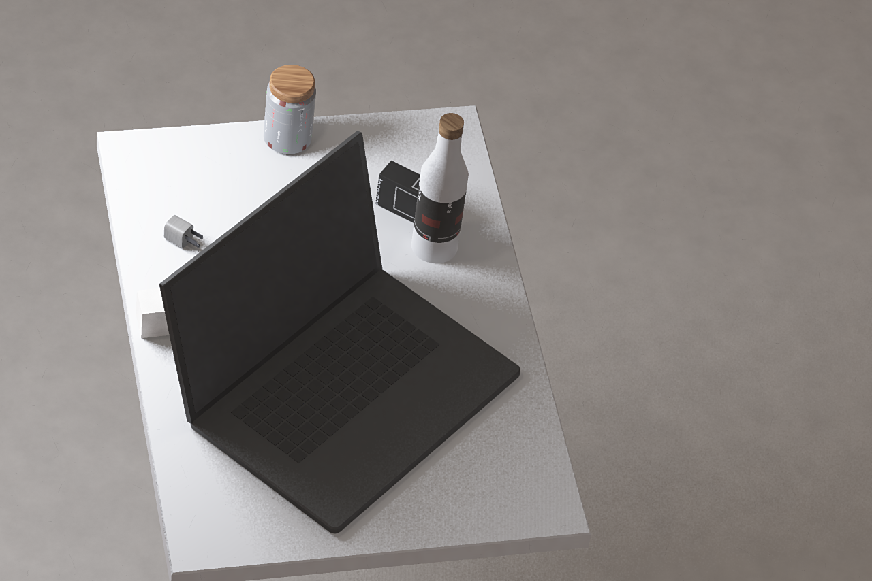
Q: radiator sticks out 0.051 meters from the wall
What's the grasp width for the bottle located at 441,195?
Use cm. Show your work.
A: Distance from the camera ≈ 422.0 cm
Opposite edges: (419, 184), (465, 191)
Apparent span = √((465 - 419)² + (191 - 184)²) = 47 px
Focal length ≈ 3380 px
Real span = distance from the camera · apparent span / focal length = 422.0 · 47 / 3380 = 5.9 cm
